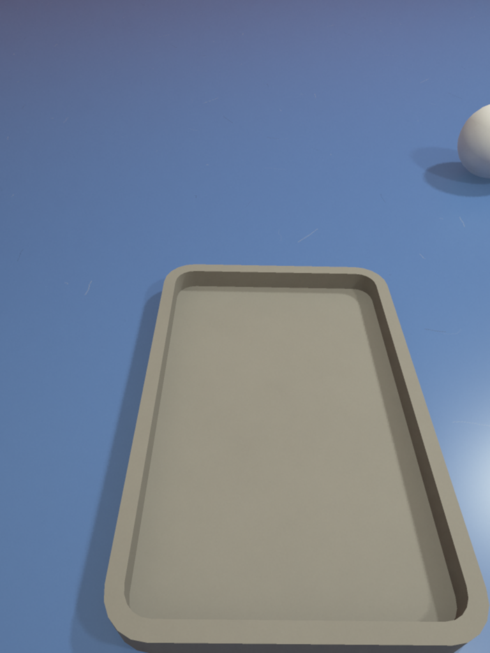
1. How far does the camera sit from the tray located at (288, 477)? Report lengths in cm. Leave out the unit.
19.8
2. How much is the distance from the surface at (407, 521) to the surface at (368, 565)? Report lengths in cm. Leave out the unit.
2.4
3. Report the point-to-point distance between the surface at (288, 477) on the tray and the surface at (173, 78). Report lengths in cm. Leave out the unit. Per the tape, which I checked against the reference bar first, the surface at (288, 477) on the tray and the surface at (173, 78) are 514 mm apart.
51.4
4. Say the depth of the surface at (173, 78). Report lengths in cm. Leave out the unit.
55.8
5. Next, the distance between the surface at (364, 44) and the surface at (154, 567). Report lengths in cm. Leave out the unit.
72.8
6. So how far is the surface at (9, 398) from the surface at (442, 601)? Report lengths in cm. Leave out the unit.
20
